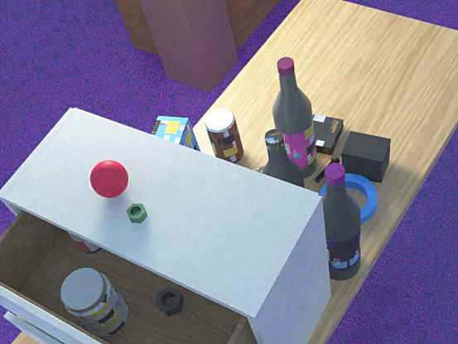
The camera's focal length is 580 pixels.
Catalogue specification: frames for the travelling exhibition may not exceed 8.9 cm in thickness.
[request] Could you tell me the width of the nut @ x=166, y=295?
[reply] 4.3 cm
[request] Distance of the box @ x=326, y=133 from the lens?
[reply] 125.7 cm
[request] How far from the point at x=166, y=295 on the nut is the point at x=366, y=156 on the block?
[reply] 49.5 cm
